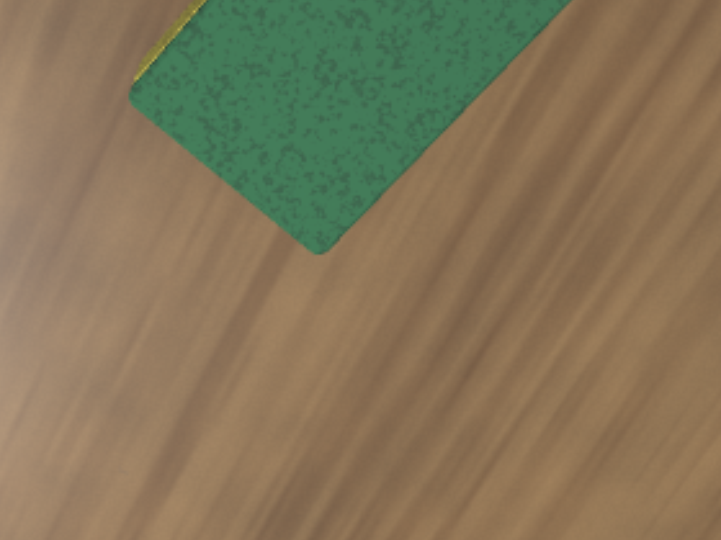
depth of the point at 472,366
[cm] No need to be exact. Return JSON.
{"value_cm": 33}
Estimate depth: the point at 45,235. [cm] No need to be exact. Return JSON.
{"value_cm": 31}
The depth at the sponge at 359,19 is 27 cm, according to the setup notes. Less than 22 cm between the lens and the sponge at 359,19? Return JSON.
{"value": false}
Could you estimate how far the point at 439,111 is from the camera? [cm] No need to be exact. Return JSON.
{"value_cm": 28}
